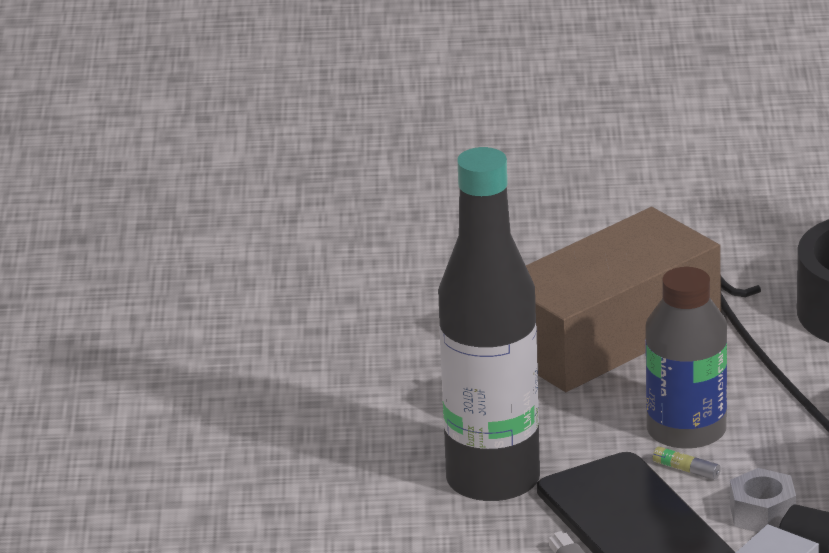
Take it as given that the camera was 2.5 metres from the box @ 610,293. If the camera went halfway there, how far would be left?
1.25 metres.

